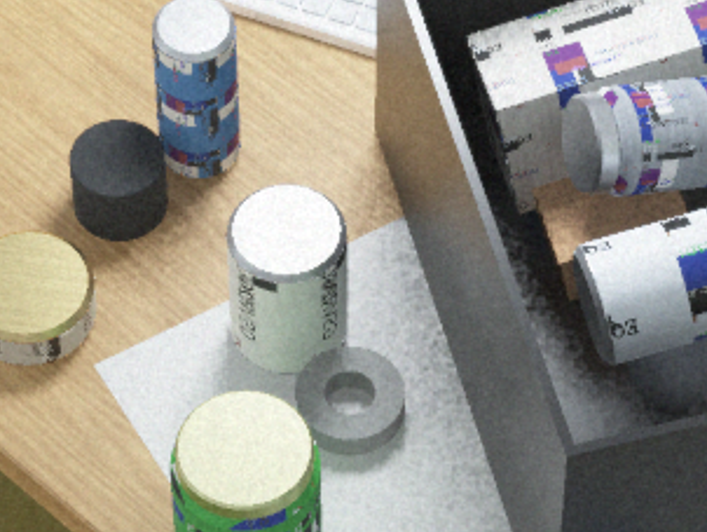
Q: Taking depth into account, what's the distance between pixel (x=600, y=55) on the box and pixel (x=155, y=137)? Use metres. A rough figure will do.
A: 0.3
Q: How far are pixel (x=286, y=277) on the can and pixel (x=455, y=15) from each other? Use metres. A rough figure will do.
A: 0.2
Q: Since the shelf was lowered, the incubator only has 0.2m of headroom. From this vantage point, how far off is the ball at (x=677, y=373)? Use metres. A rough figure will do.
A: 2.5
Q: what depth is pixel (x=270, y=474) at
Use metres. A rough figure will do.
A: 2.4
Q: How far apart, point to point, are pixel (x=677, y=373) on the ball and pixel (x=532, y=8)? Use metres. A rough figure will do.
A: 0.3
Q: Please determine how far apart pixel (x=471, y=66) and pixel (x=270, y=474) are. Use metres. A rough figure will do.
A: 0.4
